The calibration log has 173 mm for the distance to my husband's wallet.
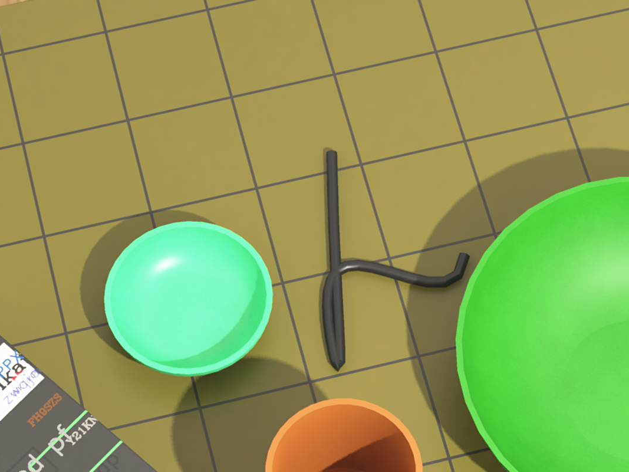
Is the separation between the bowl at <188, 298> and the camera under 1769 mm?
Yep.
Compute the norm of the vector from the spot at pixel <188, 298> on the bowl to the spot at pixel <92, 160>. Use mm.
They're about 100 mm apart.
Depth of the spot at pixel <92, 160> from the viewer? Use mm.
1238 mm from the camera.
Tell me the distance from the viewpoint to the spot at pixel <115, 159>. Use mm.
Roughly 1238 mm.
